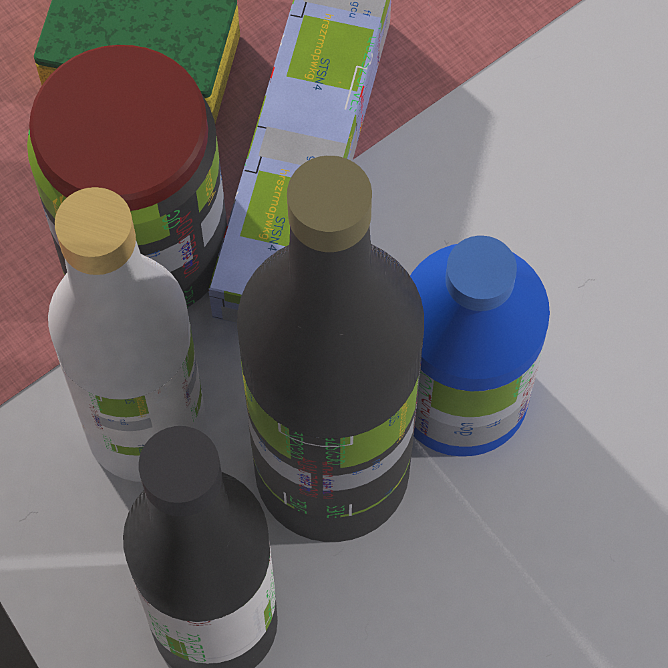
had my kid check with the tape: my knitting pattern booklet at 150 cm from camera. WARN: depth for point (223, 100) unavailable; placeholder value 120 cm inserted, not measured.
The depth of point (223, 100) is 106.3 cm.
